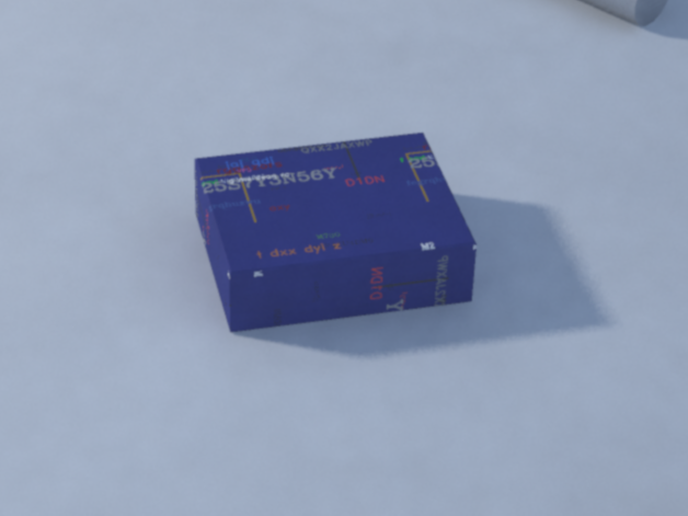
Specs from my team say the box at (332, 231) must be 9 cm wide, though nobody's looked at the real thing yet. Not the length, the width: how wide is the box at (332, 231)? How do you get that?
Distance ≈ 67.8 cm
Edge pixels: (205, 246), (462, 213)
Size in pixels = sqrt((462 - 205)^2 + (246 - 213)^2) = 259 px
Focal length ≈ 1920 px
True size = distance * size in pixels / focal length = 67.8 * 259 / 1920 = 9.1 cm
